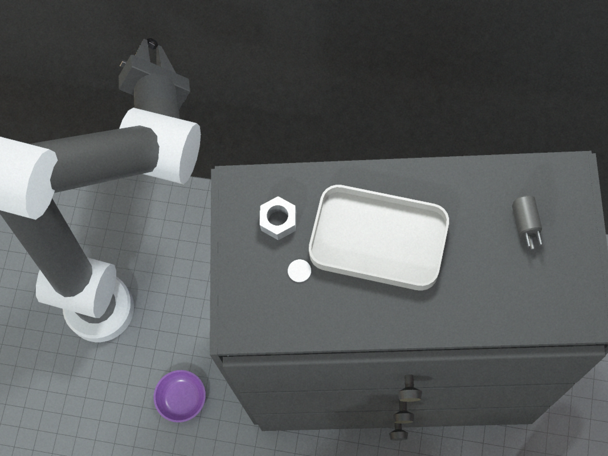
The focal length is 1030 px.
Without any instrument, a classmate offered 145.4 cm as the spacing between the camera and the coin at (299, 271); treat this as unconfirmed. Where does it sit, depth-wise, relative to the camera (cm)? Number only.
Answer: 112.7
